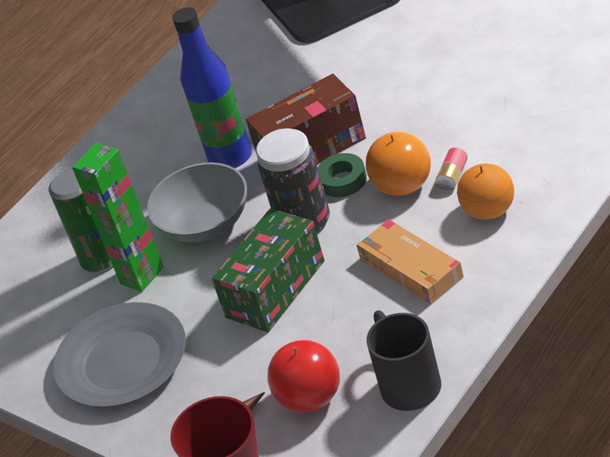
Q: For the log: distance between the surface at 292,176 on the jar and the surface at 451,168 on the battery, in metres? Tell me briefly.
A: About 0.2 meters.
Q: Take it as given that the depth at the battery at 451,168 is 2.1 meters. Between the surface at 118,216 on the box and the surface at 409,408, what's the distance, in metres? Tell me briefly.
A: It comes to 0.4 meters.
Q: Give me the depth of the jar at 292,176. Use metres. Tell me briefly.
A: It's 2 meters away.
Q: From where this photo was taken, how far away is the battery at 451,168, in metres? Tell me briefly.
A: The camera is 2.1 meters from the battery at 451,168.
